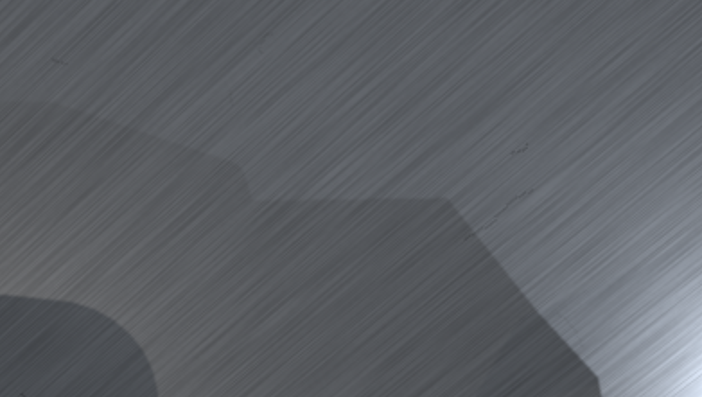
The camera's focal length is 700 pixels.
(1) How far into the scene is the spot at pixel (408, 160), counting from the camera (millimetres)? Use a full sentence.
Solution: The camera sees the spot at pixel (408, 160) at a depth of 107 mm.
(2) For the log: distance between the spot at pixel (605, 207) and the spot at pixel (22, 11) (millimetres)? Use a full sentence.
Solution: A straight line from the spot at pixel (605, 207) to the spot at pixel (22, 11) would be 92 mm long.
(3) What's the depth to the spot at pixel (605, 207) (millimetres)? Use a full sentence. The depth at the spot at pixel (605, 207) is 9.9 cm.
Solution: The depth of the spot at pixel (605, 207) is 99 mm.
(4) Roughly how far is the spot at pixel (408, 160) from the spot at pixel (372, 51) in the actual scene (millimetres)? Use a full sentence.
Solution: Taking depth into account, the spot at pixel (408, 160) and the spot at pixel (372, 51) are 16 mm apart.
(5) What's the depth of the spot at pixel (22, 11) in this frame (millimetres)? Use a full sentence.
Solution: The spot at pixel (22, 11) is at a depth of 111 mm.
